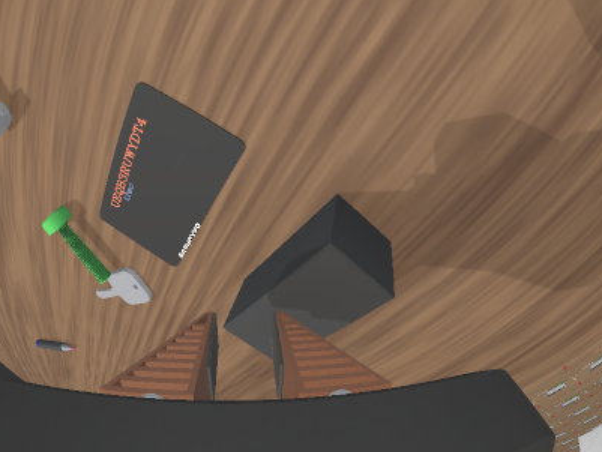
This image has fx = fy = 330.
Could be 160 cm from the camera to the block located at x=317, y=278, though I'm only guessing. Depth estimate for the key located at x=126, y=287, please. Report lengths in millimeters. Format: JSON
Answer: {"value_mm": 184}
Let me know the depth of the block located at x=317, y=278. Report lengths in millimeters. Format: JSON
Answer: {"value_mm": 110}
